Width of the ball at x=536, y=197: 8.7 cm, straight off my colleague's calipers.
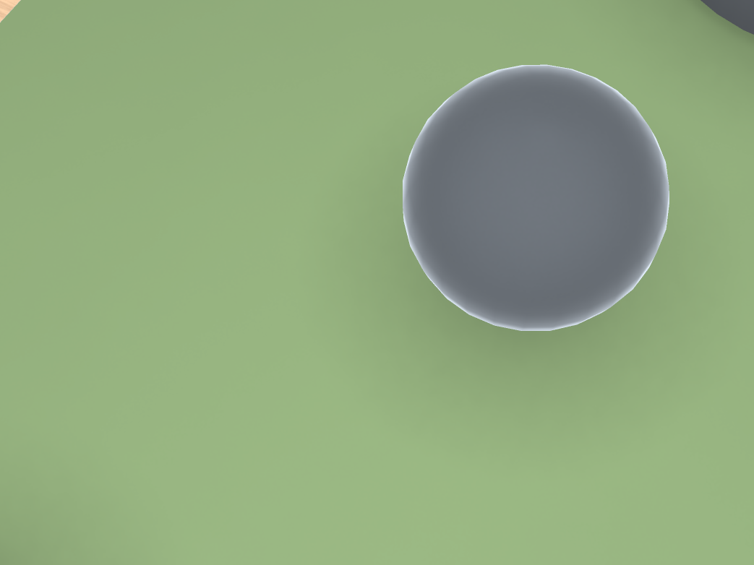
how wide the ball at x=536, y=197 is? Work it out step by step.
True span ≈ 8.7 cm (your figure)
There's nothing to calculate: the width is 8.7 cm.
